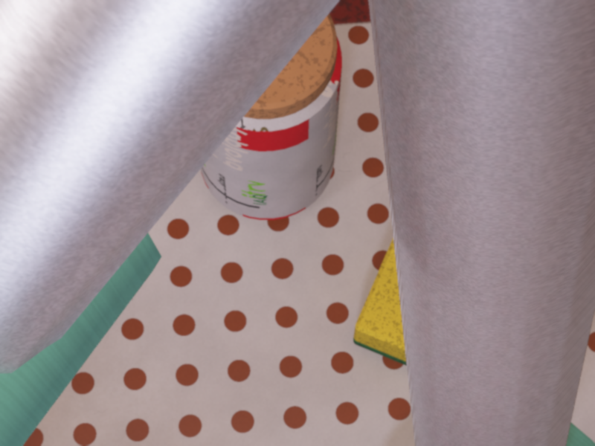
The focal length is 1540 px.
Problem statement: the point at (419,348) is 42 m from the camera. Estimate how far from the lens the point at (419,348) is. It looks closer to 42cm, so I'd double-check that 42 m.
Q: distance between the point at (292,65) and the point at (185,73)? 48cm
